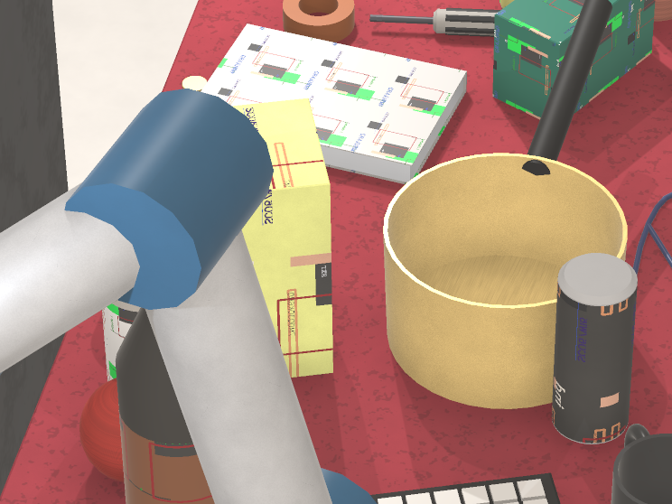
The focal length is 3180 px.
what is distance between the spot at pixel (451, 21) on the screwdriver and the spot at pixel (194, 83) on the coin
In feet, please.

0.7 feet.

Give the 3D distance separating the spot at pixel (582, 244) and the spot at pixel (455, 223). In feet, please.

0.3 feet.

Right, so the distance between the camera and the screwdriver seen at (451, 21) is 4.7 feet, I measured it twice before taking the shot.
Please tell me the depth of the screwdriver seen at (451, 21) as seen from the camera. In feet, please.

4.7 feet.

